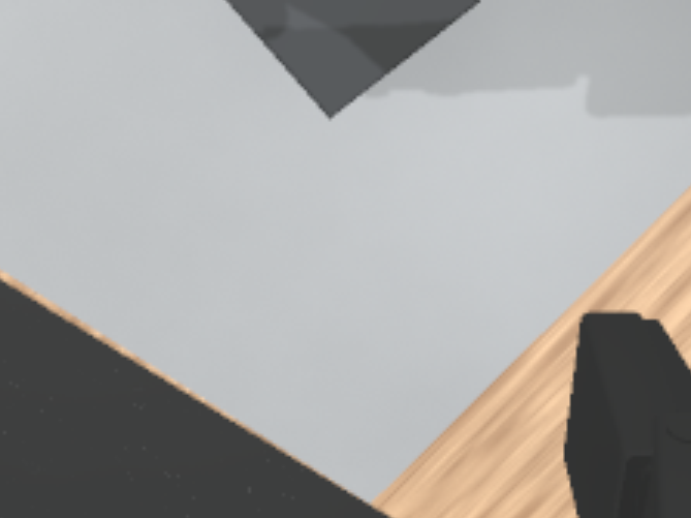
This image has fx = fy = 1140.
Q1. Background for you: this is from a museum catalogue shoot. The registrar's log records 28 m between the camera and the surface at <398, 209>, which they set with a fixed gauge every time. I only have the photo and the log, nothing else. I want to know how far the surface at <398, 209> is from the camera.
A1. 28 m can't be right. It looks like about 27.5 centimeters.

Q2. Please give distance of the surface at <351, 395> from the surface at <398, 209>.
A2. about 5.4 centimeters

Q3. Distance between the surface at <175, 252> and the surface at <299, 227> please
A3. about 3.1 centimeters

